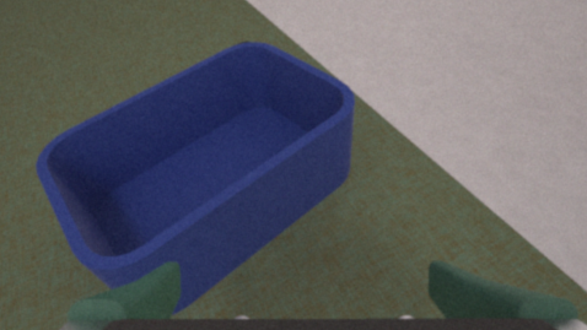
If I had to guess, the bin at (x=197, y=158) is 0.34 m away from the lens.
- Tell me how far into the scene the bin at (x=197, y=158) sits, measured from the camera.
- approx. 0.293 m
